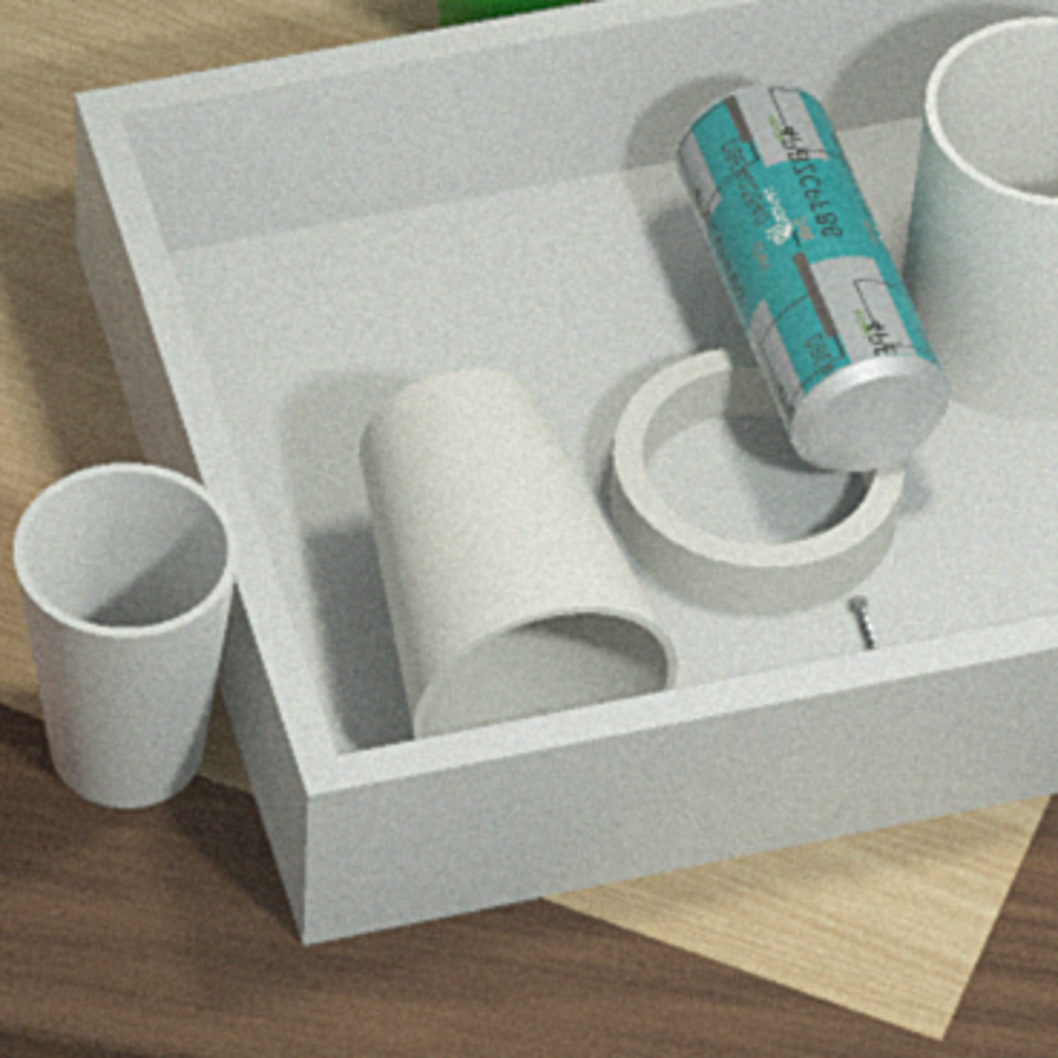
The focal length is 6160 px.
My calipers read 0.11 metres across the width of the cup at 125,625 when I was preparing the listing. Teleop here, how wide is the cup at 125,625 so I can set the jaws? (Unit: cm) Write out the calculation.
Real size ≈ 11.0 cm (from the question)
No estimate is needed, so the answer is 11.0 cm.
